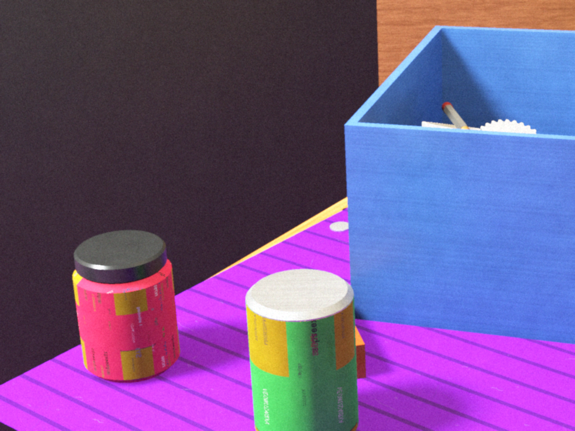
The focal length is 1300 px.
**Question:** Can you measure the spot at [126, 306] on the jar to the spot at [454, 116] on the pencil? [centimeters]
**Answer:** Close to 36.3 cm.

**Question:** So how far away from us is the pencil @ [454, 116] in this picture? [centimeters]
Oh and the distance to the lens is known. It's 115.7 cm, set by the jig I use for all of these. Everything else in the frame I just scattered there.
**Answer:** 115.7 cm.

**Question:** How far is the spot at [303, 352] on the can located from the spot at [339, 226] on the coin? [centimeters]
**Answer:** It comes to 40 cm.

